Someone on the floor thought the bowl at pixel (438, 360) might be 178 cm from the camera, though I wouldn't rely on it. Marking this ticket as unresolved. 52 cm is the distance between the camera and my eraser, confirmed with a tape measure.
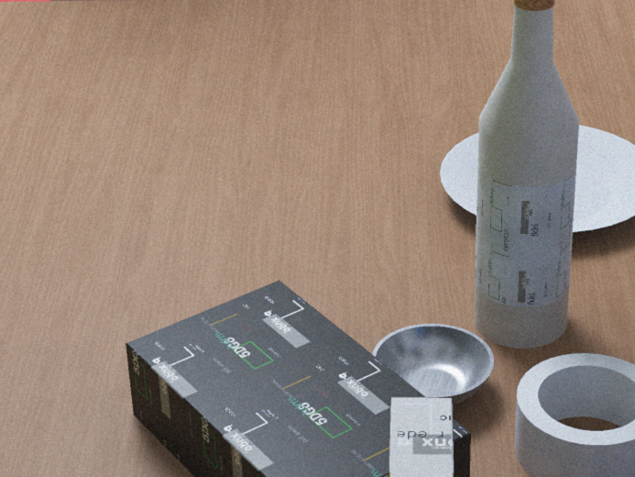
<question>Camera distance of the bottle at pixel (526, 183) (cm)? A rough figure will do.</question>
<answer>Around 122 cm.</answer>
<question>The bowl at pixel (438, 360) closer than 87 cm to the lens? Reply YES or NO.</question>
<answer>NO.</answer>
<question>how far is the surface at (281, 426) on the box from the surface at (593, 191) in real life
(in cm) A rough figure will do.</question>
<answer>Around 50 cm.</answer>
